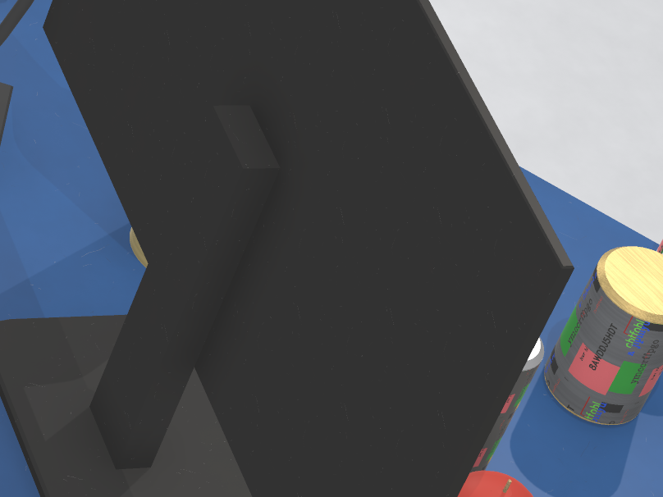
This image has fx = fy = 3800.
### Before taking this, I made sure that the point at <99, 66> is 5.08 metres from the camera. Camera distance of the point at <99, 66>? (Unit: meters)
5.08 metres

